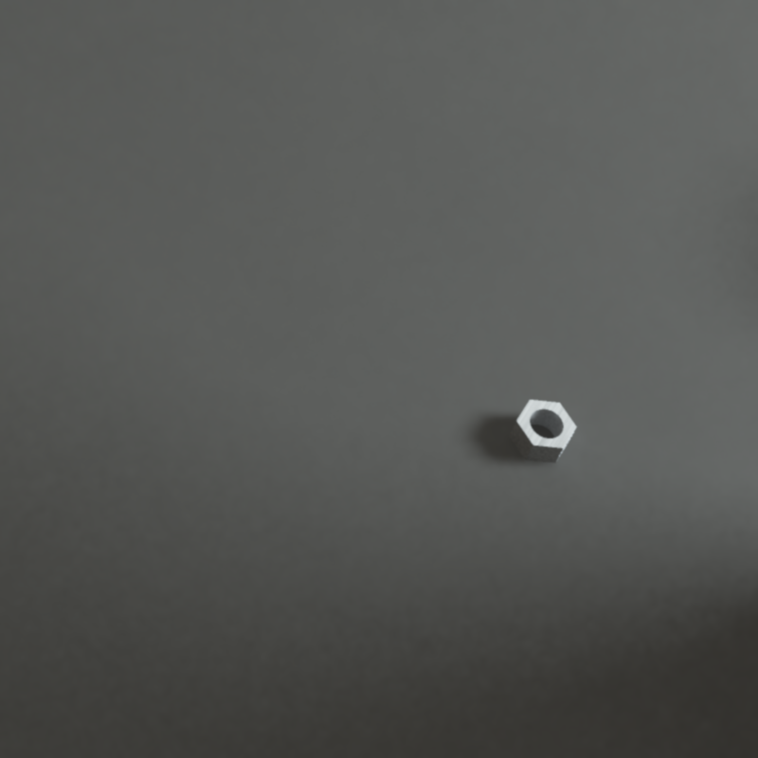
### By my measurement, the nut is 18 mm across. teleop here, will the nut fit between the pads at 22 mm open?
Yes

